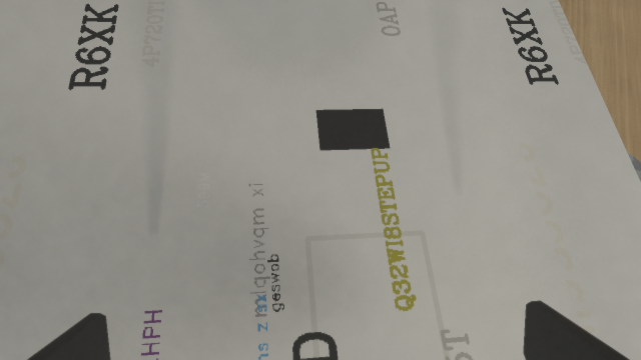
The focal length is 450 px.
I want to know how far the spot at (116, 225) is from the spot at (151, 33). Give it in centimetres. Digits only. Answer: 7.6
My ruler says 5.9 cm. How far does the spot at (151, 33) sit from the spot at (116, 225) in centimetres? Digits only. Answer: 5.9
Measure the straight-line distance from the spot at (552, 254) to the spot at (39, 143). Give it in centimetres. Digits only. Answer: 12.8
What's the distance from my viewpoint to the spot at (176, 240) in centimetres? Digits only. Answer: 10.3
